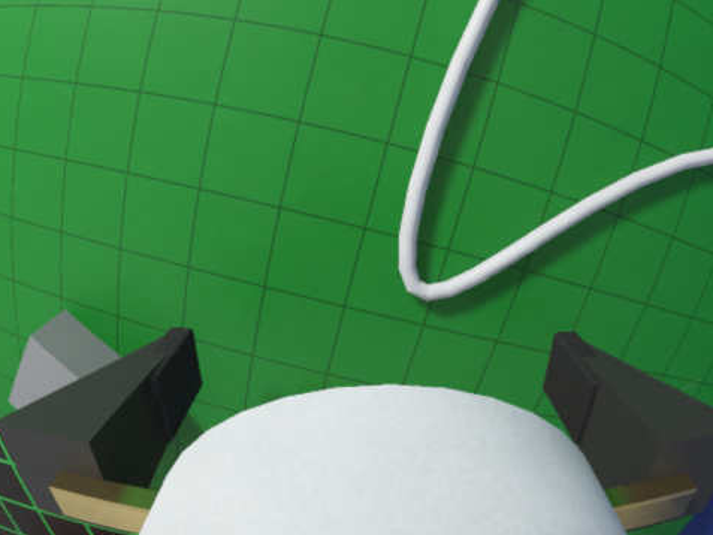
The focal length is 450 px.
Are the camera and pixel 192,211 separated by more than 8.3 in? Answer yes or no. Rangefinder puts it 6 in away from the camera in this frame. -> no
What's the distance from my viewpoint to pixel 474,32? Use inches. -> 4.9
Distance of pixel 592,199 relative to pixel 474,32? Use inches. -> 2.7
